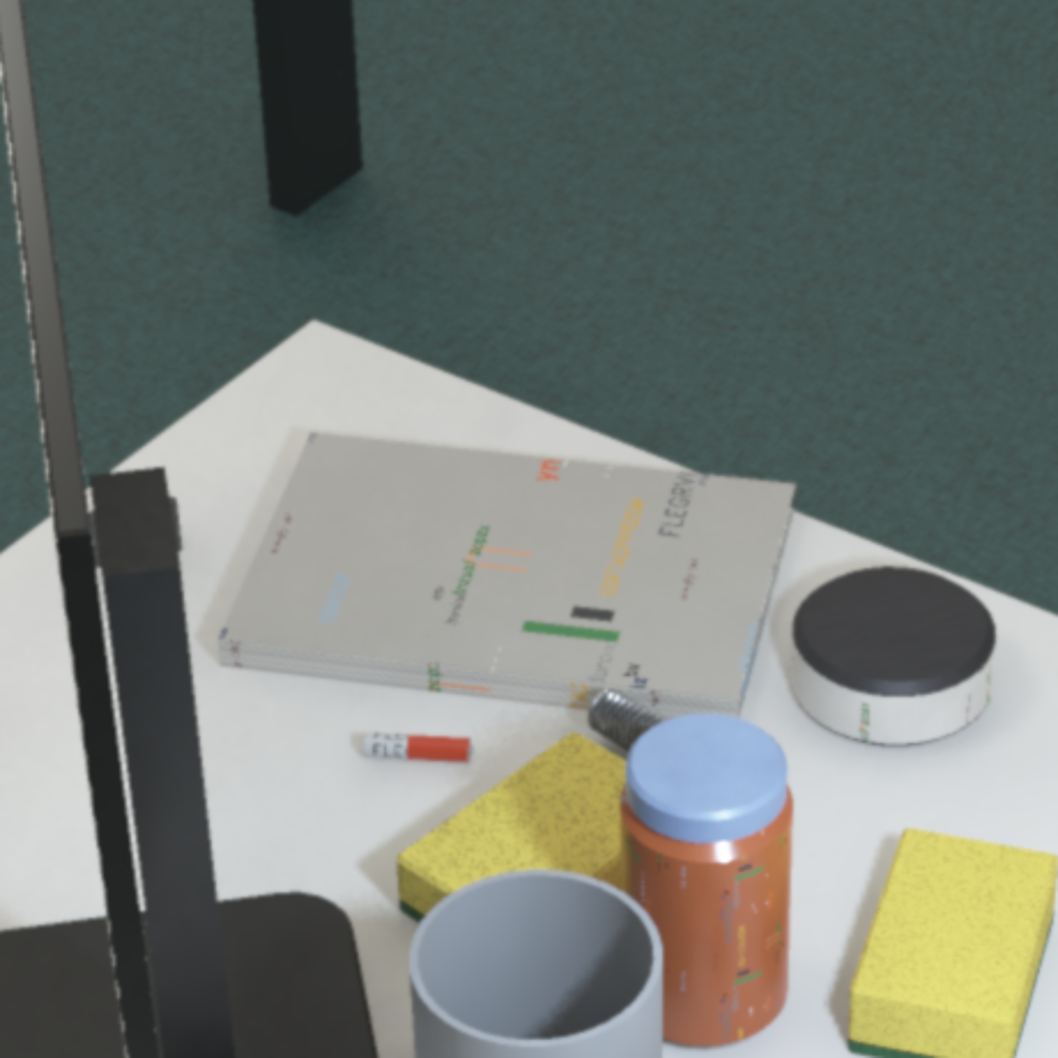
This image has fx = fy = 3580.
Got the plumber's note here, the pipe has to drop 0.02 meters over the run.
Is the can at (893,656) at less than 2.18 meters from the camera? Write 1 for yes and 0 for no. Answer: 1
